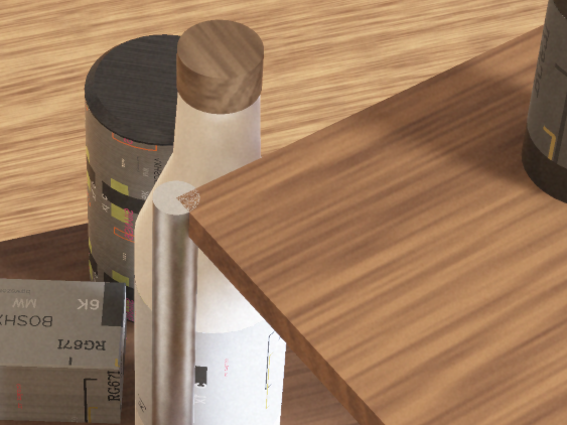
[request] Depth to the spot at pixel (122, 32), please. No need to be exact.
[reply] 240 cm
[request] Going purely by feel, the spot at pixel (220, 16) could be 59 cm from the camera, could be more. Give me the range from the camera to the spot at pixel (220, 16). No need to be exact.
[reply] 242 cm
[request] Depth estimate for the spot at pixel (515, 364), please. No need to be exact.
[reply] 65 cm
